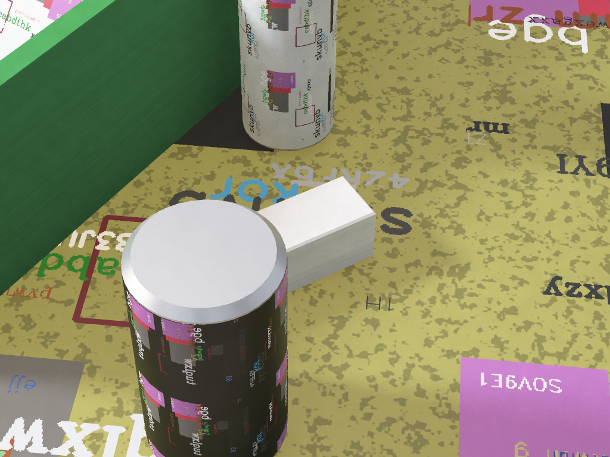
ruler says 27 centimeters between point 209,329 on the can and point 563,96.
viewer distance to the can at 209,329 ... 36 centimeters
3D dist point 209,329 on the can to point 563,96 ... 27 centimeters
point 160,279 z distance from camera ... 36 centimeters
